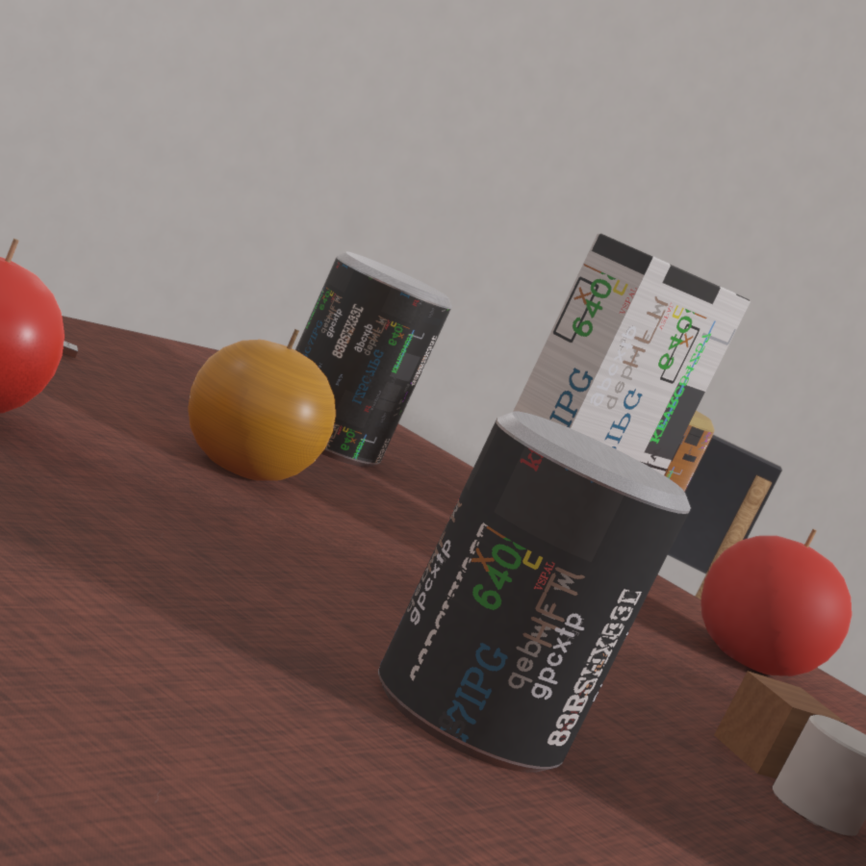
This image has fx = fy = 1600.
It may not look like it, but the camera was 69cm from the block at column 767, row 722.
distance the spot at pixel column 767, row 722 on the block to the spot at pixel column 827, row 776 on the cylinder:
4.6cm
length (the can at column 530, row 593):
12cm
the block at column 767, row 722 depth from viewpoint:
69cm
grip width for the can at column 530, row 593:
7.2cm
